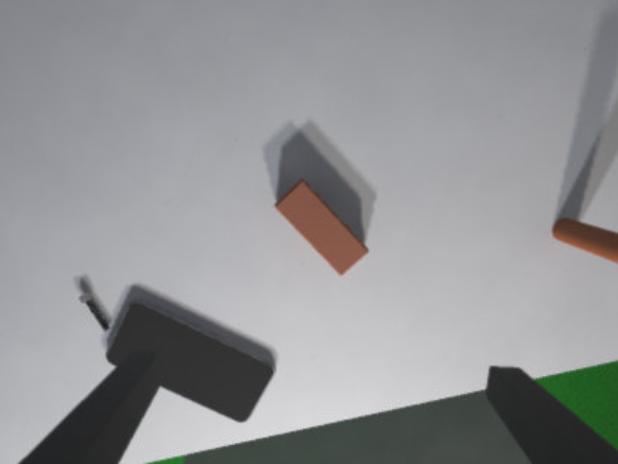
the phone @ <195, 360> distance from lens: 37 cm
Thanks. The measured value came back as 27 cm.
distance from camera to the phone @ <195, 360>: 27 cm
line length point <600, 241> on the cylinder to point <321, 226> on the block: 14.5 cm
